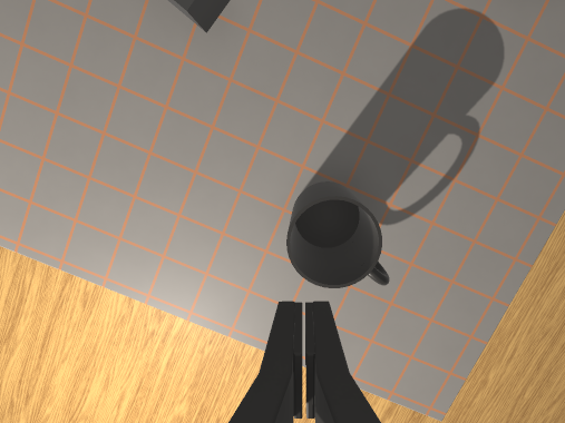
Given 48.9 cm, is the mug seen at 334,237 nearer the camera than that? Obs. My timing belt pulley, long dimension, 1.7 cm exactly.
Yep.
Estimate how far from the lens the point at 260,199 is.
Approximately 37.6 cm.
